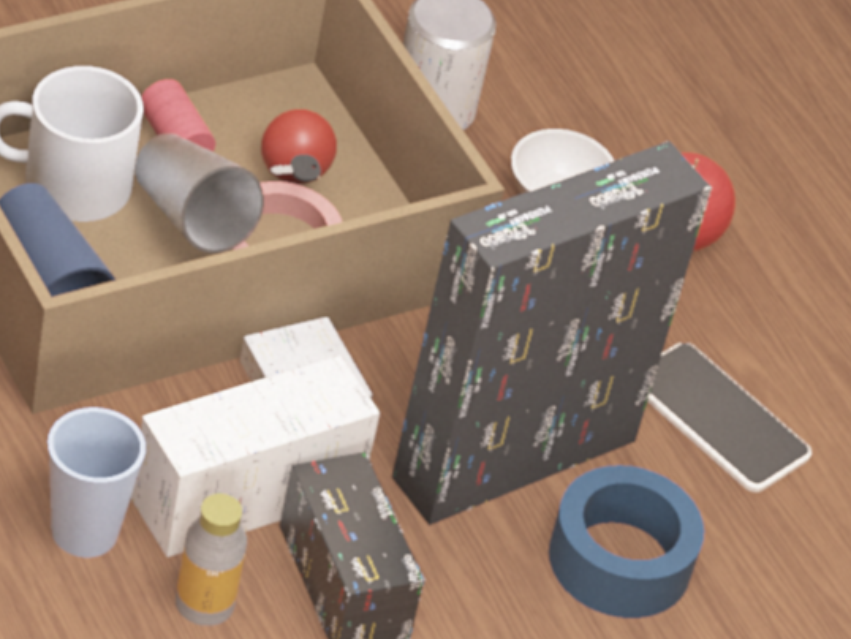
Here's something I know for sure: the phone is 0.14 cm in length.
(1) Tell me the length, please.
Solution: That 0.14 cm doesn't fit this picture. I'd estimate 0.14 metres.
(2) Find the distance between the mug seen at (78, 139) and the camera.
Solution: Approximately 2.84 metres
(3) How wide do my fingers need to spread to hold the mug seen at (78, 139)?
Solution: Approximately 0.11 metres
